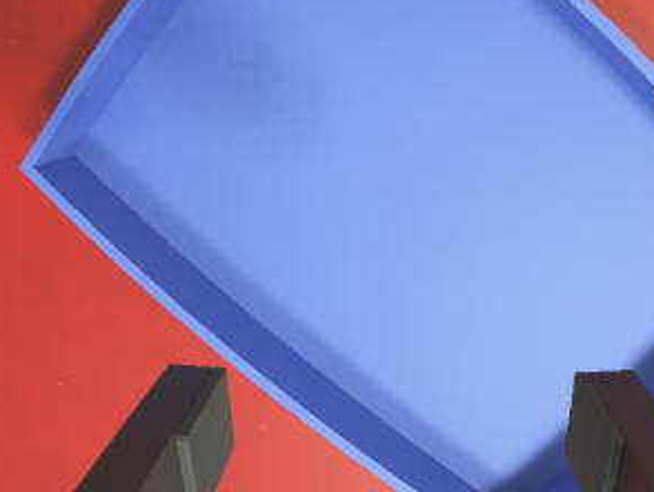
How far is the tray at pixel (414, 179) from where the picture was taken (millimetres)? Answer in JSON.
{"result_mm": 233}

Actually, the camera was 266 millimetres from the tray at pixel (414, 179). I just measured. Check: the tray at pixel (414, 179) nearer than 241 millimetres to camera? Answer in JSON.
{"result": false}

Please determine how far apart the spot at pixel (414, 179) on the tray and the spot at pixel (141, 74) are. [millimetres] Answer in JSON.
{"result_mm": 130}

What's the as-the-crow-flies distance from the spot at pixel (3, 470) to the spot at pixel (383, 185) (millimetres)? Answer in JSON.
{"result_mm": 306}

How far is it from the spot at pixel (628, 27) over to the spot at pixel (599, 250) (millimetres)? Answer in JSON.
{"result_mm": 98}

